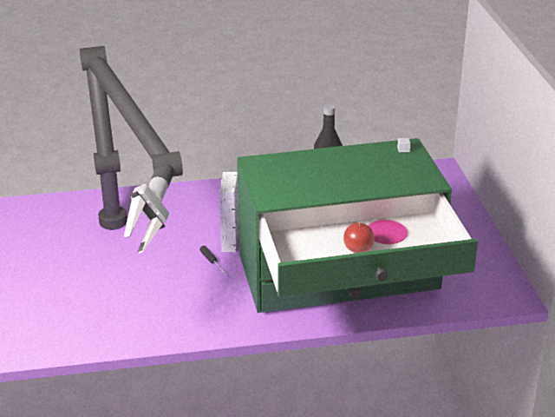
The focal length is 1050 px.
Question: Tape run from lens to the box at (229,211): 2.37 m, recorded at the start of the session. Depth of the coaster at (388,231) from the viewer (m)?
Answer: approximately 2.18 m

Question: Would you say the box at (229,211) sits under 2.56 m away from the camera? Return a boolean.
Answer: true

